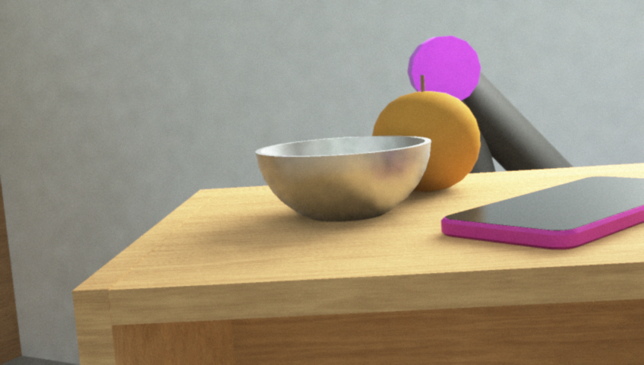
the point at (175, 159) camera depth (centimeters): 382.1
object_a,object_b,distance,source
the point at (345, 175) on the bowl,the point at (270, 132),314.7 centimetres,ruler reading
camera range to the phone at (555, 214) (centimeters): 38.7
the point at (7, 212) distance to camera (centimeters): 441.7
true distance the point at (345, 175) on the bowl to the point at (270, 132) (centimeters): 314.7
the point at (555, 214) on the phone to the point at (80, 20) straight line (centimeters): 385.7
